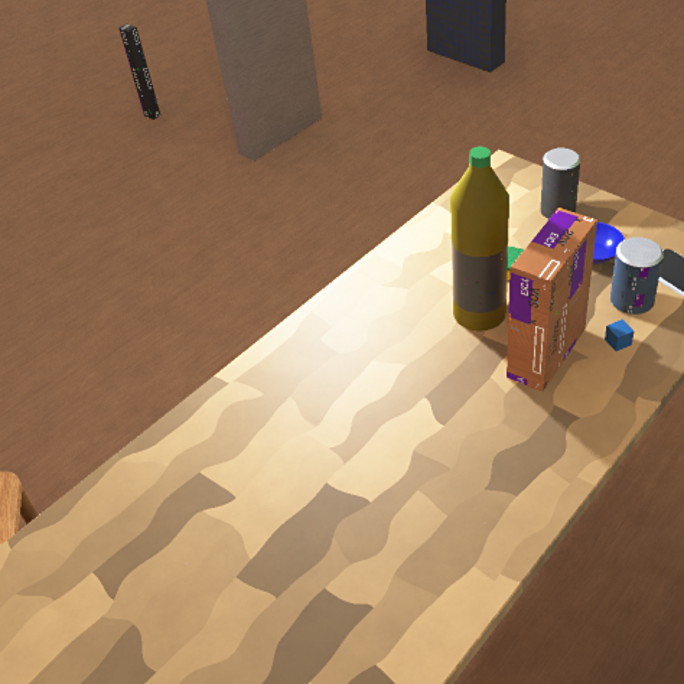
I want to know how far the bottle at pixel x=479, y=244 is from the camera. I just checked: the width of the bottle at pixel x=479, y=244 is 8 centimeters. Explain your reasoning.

Real size ≈ 8.0 cm (your figure)
Endpoints: (452, 238), (507, 238)
Size in pixels = 507 - 452 = 55 px
Focal length ≈ 910 px
Depth = focal length × real size / size in pixels = 910 × 8.0 / 55 = 132.4 cm
